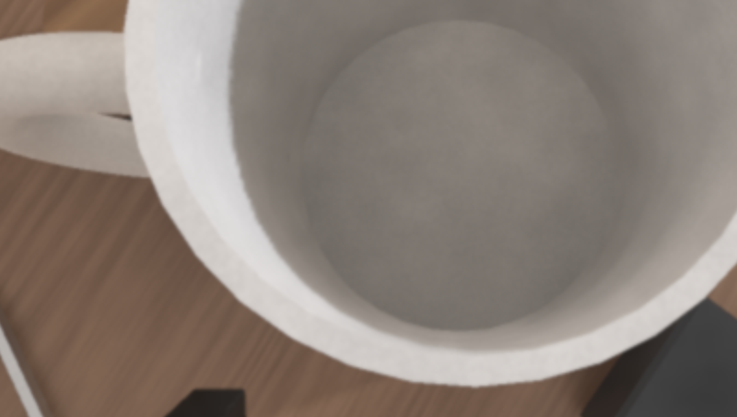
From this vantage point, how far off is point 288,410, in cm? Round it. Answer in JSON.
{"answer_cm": 19}

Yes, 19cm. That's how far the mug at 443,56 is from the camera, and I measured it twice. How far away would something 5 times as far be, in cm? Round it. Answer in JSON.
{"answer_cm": 95}

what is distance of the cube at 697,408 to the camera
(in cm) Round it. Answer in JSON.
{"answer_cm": 15}

